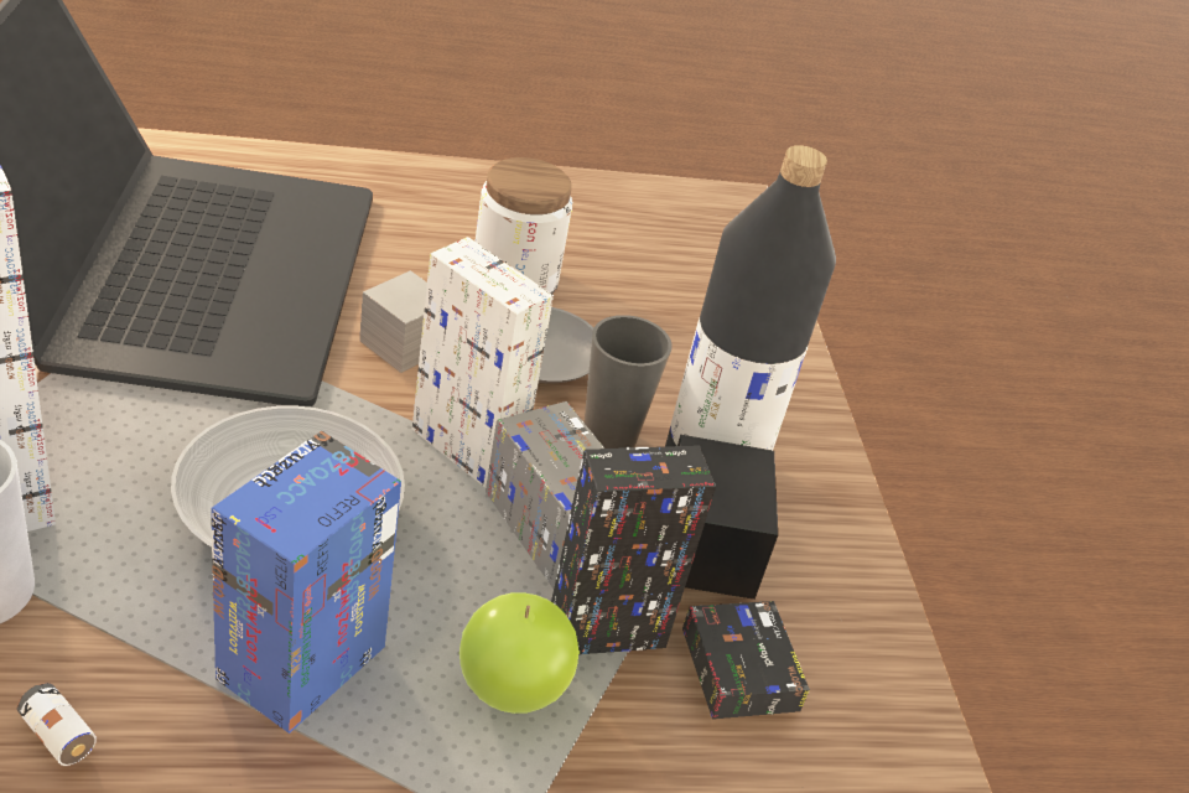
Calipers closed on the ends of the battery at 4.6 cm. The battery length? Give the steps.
True span ~ 4.6 cm (your figure)
Answer: 4.6 cm
